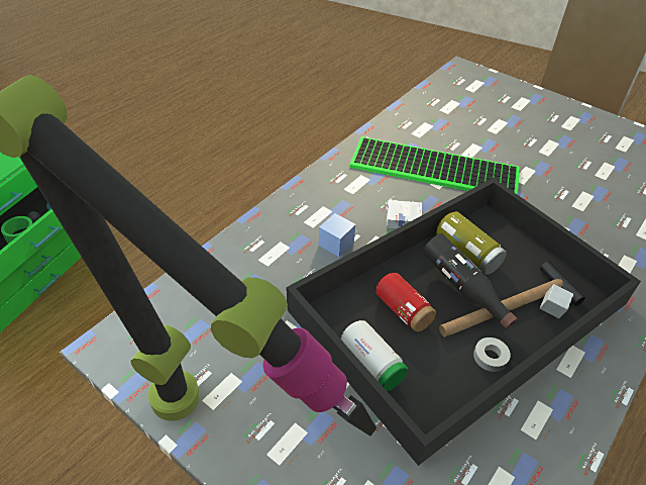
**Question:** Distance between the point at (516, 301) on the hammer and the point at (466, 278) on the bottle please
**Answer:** approx. 0.122 meters

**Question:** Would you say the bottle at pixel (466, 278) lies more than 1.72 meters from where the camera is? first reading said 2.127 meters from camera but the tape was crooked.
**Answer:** no

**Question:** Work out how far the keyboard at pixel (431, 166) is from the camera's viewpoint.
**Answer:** approx. 1.505 meters

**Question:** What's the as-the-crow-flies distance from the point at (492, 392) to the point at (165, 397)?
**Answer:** approx. 0.562 meters

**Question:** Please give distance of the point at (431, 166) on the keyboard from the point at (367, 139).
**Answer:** approx. 0.196 meters

